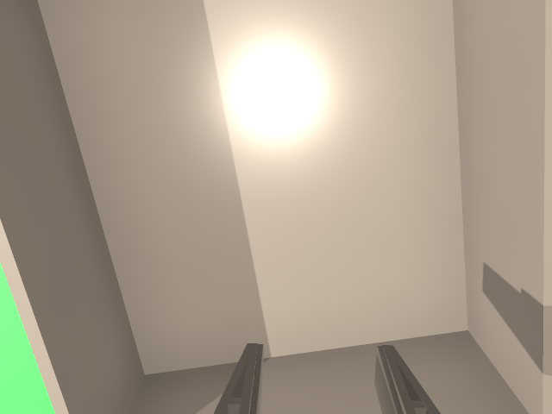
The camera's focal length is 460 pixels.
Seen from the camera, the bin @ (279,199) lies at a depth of 27 cm.
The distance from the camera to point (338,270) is 28 cm.
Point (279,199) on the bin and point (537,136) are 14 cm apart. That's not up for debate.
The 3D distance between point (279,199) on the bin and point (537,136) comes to 14 cm.
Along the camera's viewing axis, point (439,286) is 29 cm out.
